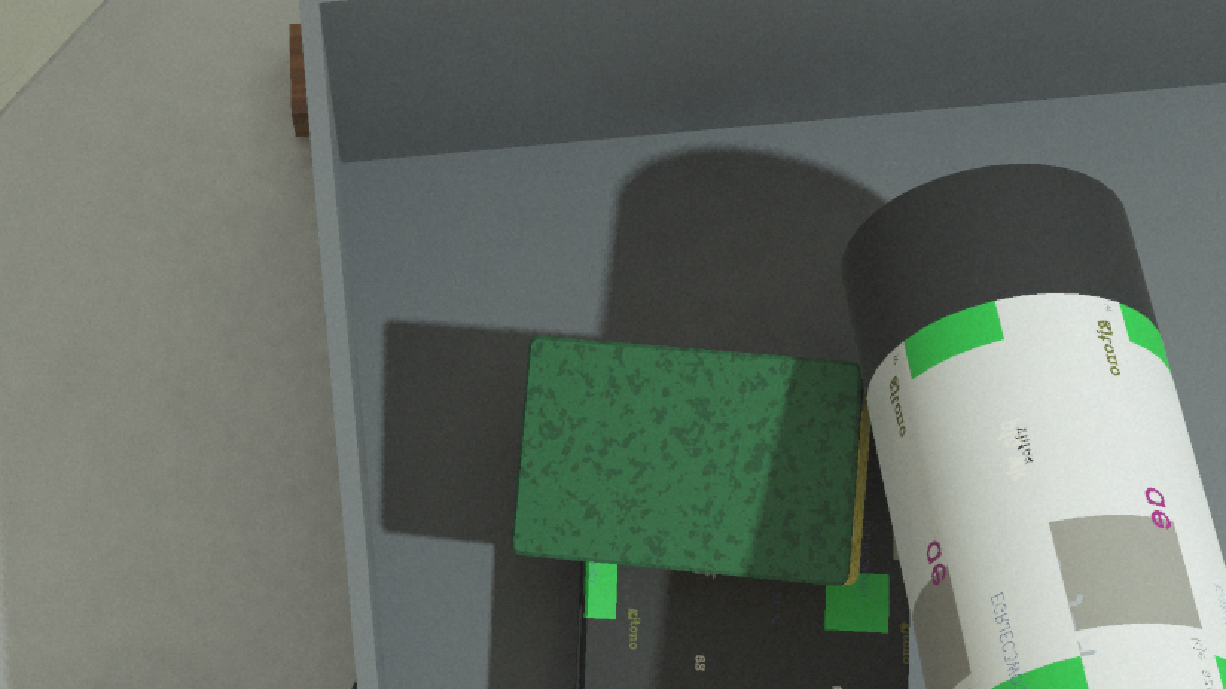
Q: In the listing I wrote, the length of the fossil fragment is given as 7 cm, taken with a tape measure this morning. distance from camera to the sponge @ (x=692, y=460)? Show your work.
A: Physical size ≈ 9.1 cm
Opposite edges: (520, 446), (864, 475)
Apparent size = sqrt((864 - 520)^2 + (475 - 446)^2) = 345 px
Focal length ≈ 3180 px
Distance from the camera = focal length * physical size / apparent size = 3180 * 9.1 / 345 = 83.9 cm
